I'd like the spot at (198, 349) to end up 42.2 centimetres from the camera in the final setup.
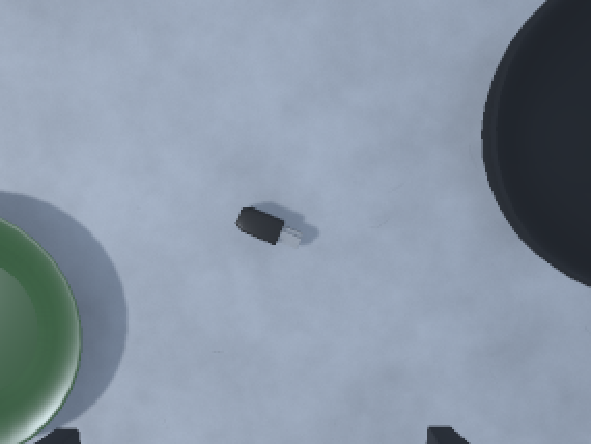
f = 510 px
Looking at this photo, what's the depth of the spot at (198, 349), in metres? It's 0.374 m away.
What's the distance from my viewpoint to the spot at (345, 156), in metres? Roughly 0.361 m.
